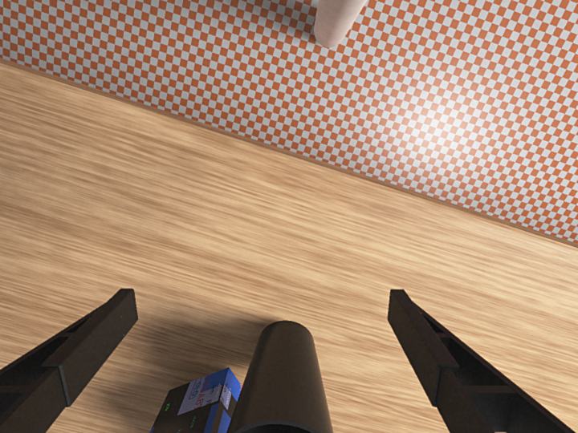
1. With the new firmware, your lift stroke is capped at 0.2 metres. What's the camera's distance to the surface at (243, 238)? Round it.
0.25 metres
